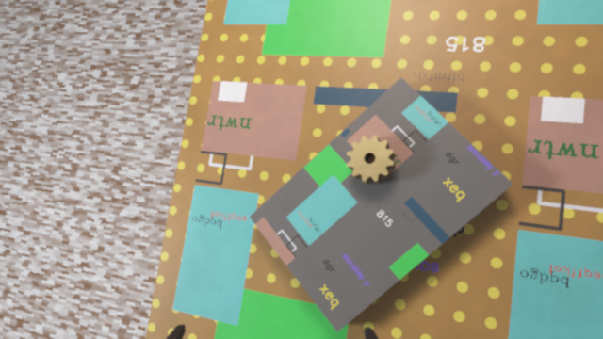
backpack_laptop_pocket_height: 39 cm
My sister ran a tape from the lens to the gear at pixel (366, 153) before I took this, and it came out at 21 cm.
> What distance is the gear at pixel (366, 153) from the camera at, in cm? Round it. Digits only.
21
